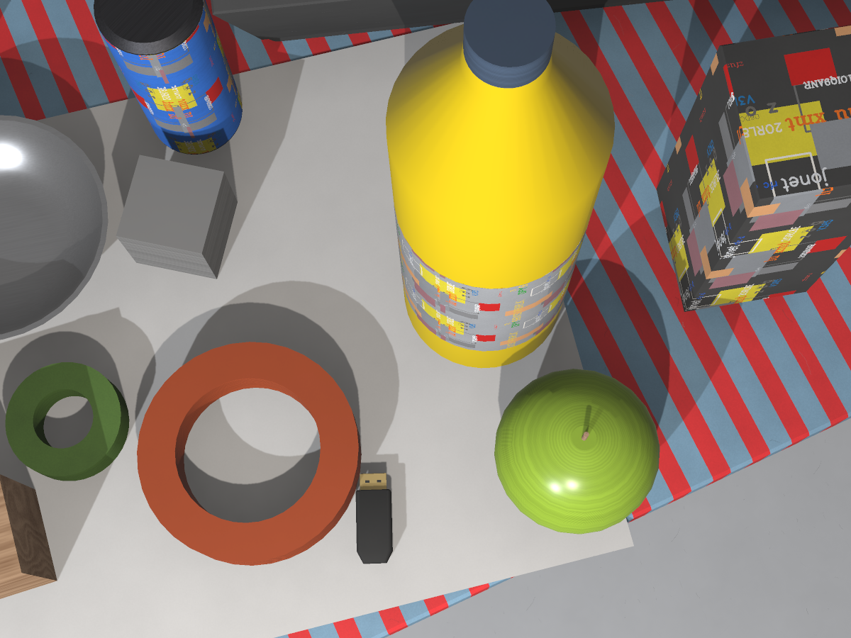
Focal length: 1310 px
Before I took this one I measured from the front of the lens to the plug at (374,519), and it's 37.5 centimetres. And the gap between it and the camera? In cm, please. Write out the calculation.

Depth = 37.5 cm (from the question)
No estimate is needed, so the answer is 37.5 cm.
